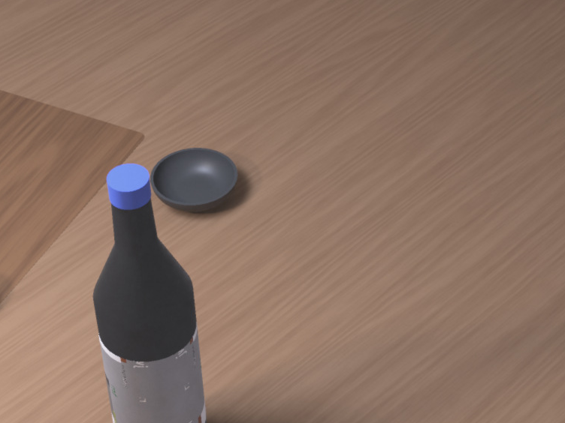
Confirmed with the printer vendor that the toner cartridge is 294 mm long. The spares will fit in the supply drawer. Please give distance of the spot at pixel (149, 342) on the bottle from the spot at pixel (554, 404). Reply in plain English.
From the spot at pixel (149, 342) on the bottle to the spot at pixel (554, 404) it is 373 mm.

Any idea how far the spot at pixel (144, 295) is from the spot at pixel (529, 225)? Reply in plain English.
The 3D distance between the spot at pixel (144, 295) and the spot at pixel (529, 225) comes to 487 mm.

